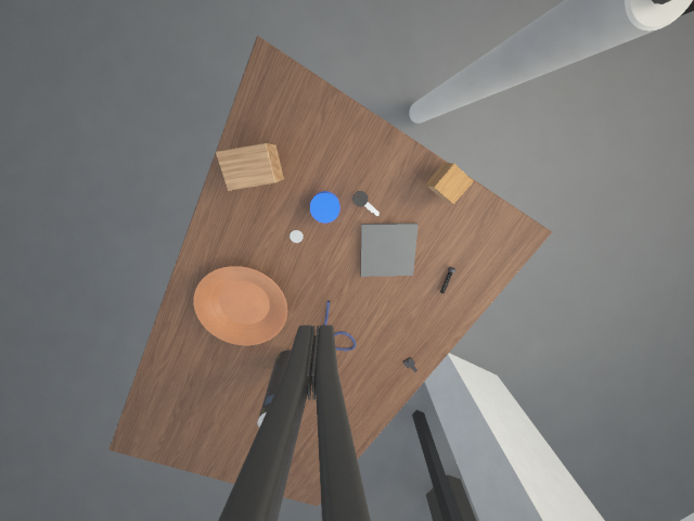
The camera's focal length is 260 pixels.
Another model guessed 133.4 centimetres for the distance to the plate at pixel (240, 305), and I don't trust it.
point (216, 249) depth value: 41.4 centimetres
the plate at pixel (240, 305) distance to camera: 44.9 centimetres
